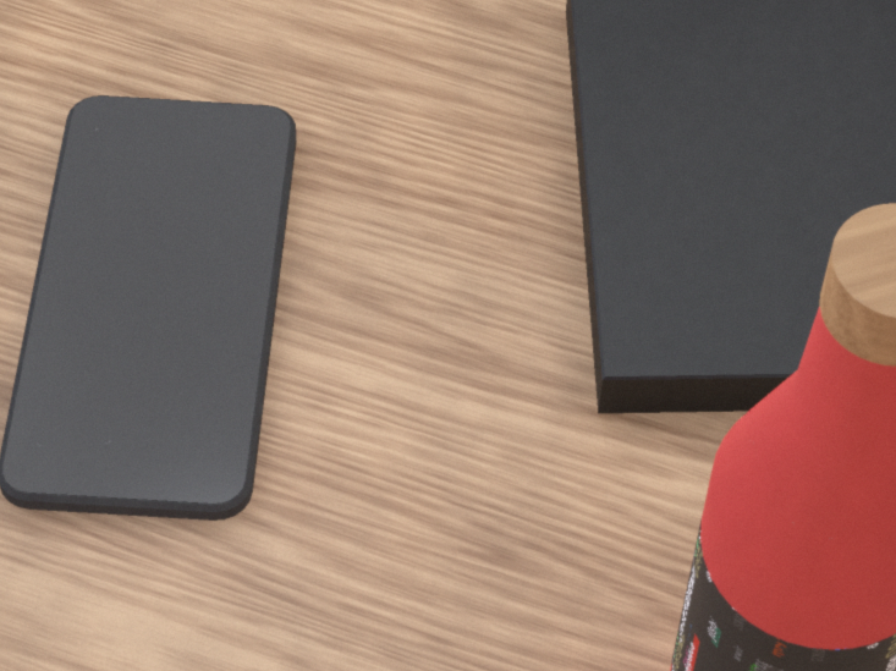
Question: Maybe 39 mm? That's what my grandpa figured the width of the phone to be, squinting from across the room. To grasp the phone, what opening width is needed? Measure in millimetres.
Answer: The physical width of the phone comes out to 78 millimeters.

